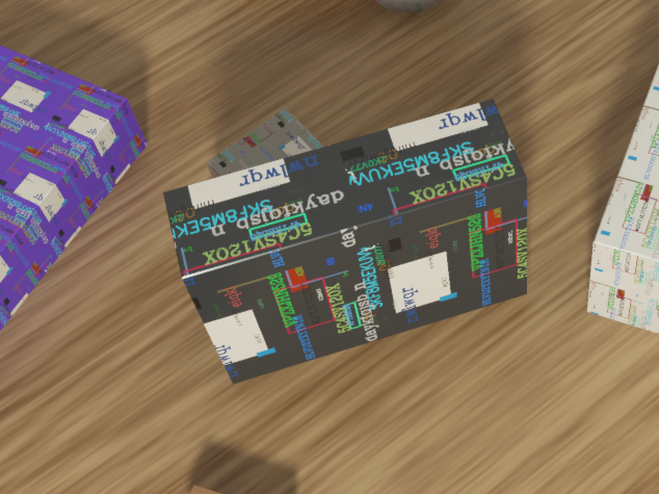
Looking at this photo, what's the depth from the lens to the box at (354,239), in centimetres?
69.7 cm
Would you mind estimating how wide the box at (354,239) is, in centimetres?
20.2 cm
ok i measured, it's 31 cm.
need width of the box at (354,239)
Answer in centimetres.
31 cm
